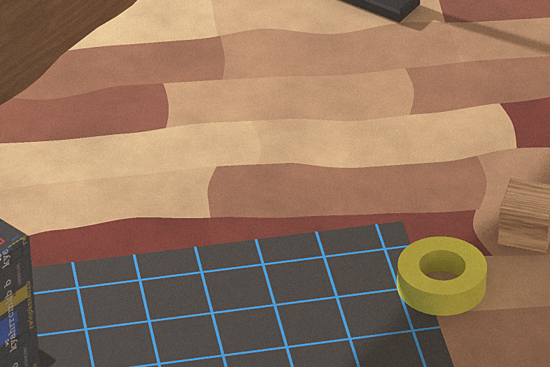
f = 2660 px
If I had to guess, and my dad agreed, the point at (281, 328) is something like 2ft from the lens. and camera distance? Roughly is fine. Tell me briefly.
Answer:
6ft from the camera.
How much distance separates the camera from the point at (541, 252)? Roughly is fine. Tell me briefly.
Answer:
Its depth is about 6ft.
